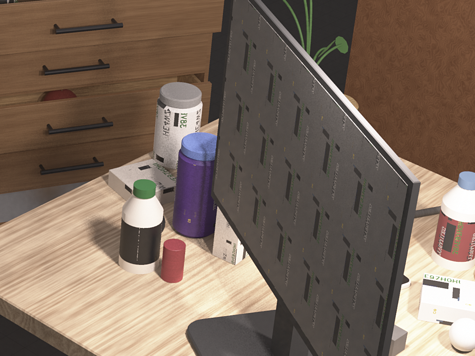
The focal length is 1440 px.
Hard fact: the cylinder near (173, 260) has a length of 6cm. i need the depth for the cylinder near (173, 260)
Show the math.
Actual size = 6.0 cm (given)
Opposite edges: (171, 283), (175, 238)
Size in the image = √((175 - 171)² + (283 - 238)²) = 45 px
Depth = focal length · actual size / size in the image = 1440 · 6.0 / 45 = 192.0 cm
